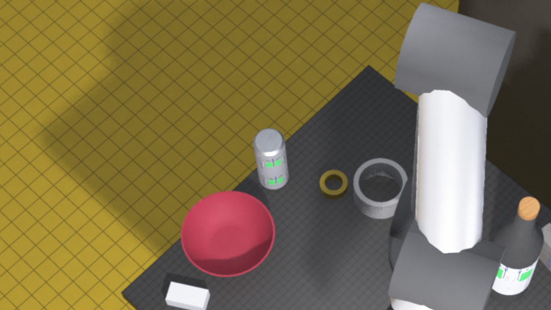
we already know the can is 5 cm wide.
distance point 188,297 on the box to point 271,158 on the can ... 26 cm
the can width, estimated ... 5 cm
